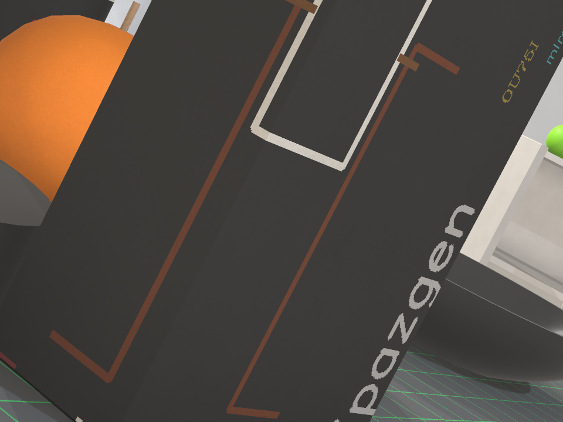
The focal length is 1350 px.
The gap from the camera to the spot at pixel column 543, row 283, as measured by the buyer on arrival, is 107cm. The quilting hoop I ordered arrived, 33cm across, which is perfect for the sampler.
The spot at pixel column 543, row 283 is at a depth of 107cm.
